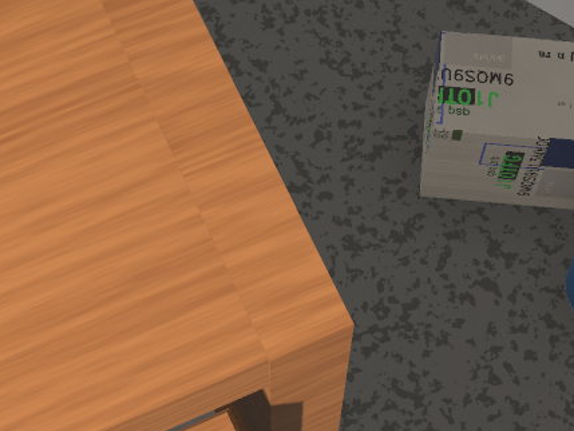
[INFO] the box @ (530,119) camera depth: 81 cm
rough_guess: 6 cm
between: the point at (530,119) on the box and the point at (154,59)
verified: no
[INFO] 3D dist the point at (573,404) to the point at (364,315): 13 cm
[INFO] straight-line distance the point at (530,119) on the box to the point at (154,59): 53 cm
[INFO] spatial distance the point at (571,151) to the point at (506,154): 4 cm
